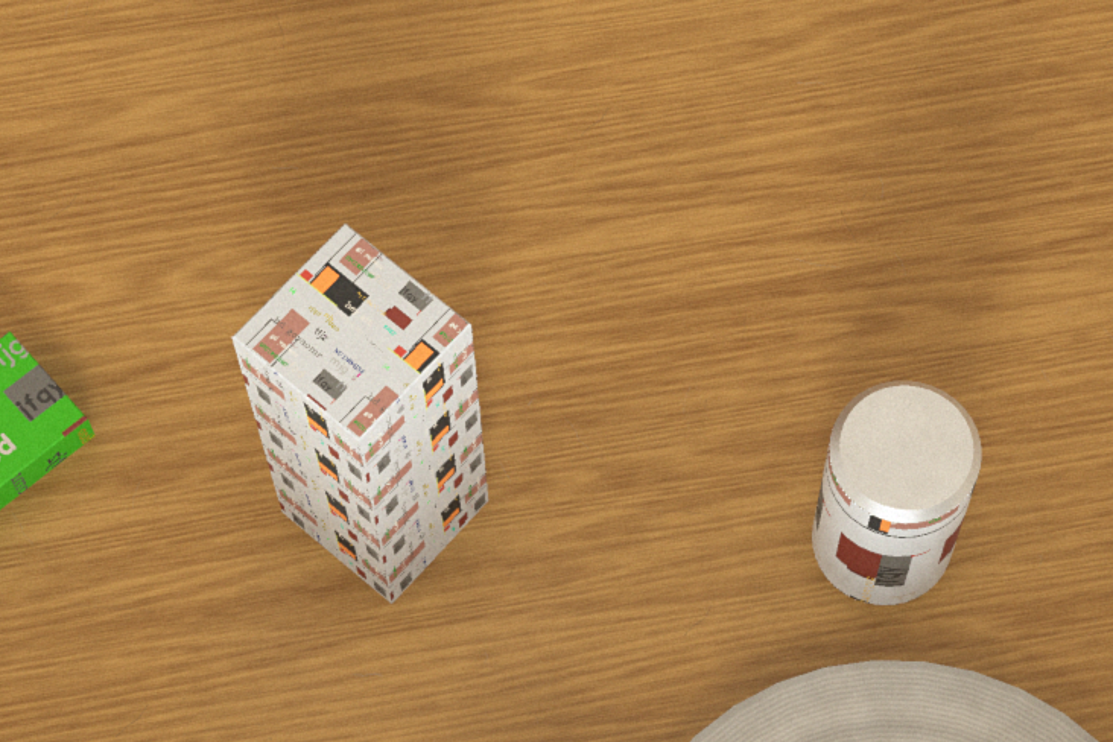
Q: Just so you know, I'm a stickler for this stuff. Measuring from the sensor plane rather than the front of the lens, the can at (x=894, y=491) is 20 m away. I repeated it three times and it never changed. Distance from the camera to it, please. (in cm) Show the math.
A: 20 m can't be right, so I'll go by the picture.
True size: about 6.3 cm
Edges: (824, 469), (962, 515)
Size in the image = sqrt((962 - 824)^2 + (515 - 469)^2) = 145 px
Focal length: about 3000 px
Distance = focal length * true size / size in the image = 3000 * 6.3 / 145 = 130.3 cm
